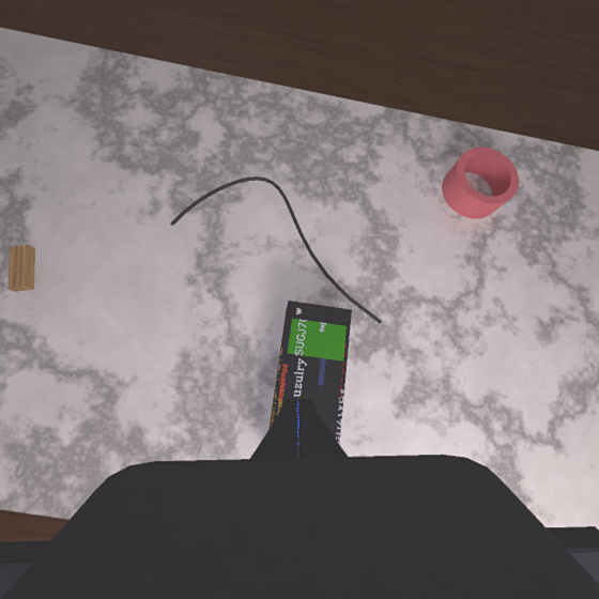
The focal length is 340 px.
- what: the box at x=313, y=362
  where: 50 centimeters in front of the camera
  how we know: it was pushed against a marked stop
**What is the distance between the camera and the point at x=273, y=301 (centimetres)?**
59

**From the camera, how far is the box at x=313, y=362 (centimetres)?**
50

